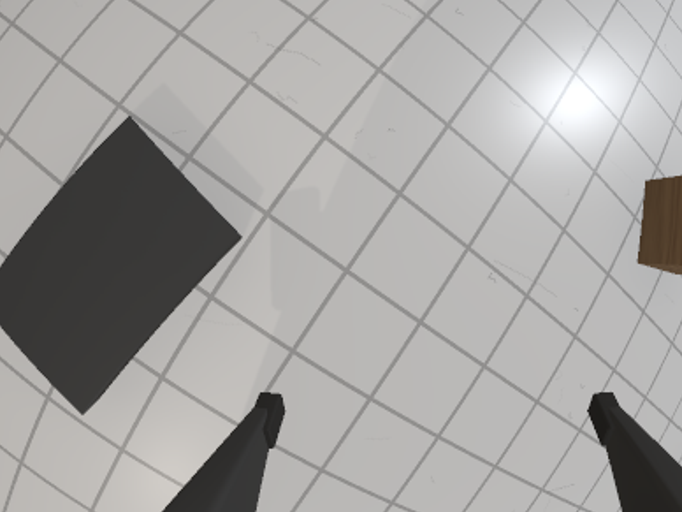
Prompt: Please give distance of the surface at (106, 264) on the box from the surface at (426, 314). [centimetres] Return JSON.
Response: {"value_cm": 13.8}

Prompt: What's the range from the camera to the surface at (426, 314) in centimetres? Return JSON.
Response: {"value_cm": 20.3}

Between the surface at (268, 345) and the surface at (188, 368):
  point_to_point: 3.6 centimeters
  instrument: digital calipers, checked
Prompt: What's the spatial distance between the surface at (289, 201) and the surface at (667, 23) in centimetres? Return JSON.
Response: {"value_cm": 29.7}

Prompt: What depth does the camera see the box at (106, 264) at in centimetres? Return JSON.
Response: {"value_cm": 15}

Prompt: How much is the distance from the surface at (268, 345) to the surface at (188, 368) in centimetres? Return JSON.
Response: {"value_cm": 3.6}

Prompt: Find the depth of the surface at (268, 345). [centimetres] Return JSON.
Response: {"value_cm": 18.7}

